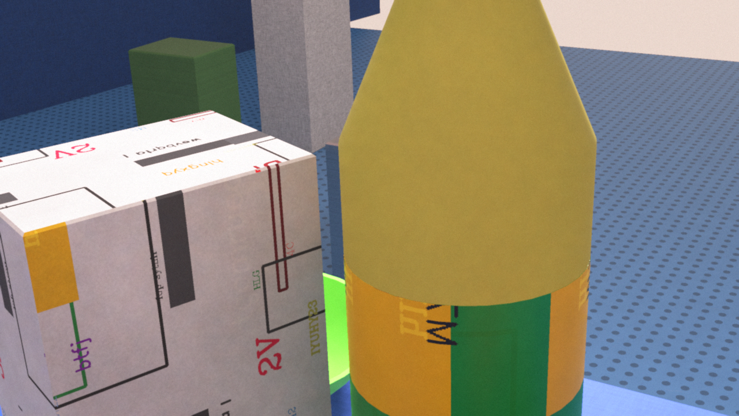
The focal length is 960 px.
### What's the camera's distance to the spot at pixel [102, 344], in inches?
10.5 inches

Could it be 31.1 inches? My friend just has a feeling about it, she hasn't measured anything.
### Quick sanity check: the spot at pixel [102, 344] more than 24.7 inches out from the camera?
no

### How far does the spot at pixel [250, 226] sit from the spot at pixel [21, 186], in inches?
2.6 inches

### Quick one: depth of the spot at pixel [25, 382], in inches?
11.2 inches

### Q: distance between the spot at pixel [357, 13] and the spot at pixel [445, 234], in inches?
203.6 inches

